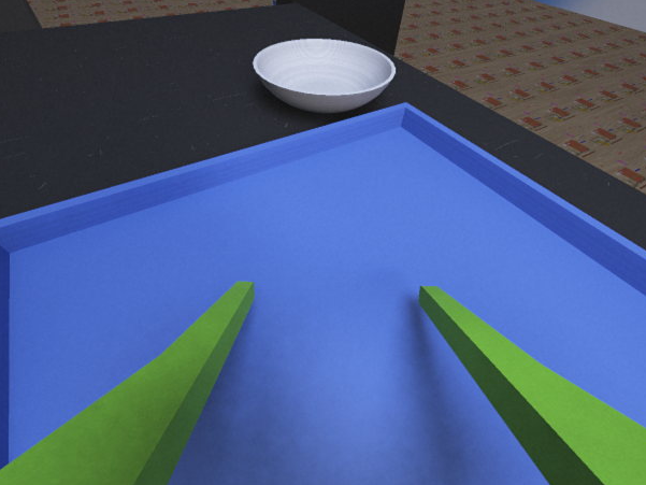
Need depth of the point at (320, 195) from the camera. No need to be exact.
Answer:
20 cm
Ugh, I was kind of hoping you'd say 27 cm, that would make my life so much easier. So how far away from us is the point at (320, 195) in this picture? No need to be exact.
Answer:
20 cm
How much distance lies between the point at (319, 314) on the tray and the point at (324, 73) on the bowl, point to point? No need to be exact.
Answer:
27 cm
